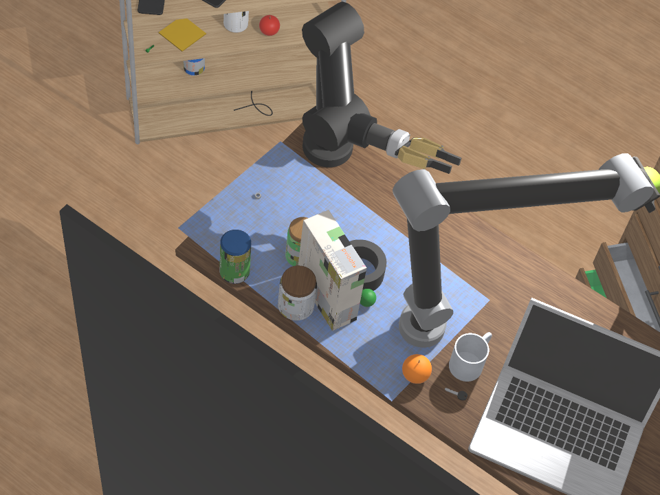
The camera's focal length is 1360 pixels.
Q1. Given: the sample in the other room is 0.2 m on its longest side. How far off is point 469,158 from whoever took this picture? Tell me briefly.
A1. Depth: 4.35 m.

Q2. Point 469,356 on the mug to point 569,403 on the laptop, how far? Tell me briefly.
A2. Around 0.23 m, point to point.

